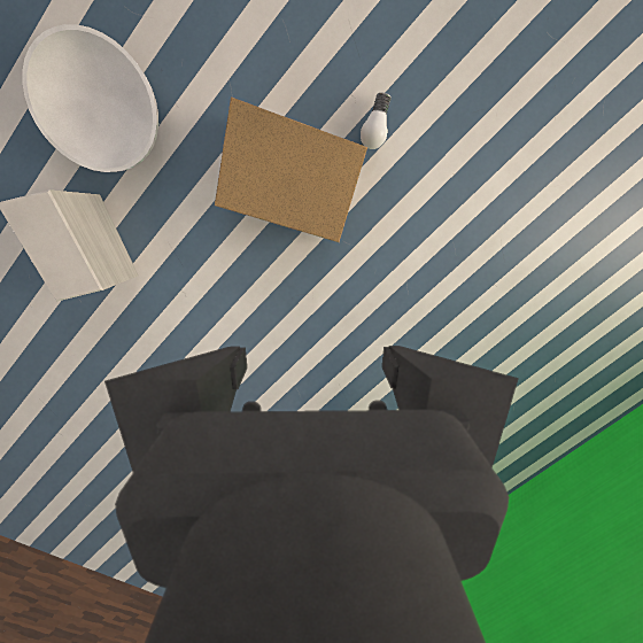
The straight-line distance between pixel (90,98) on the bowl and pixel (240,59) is 13.1 centimetres.
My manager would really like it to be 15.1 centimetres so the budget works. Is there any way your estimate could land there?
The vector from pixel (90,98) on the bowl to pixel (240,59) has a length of 13.1 centimetres.
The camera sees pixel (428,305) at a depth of 33.9 centimetres.
